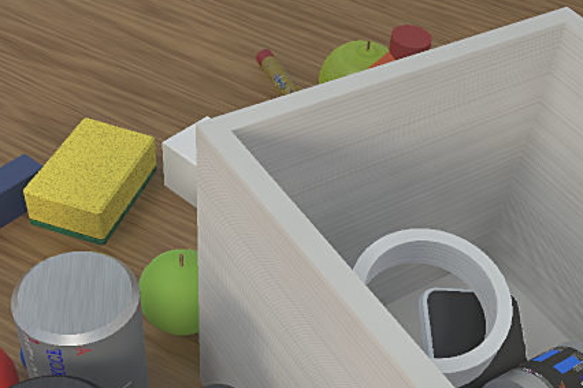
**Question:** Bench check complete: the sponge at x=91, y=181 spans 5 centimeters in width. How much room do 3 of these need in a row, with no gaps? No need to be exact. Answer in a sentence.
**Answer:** Going by the figure you gave, it's 15 centimeters.

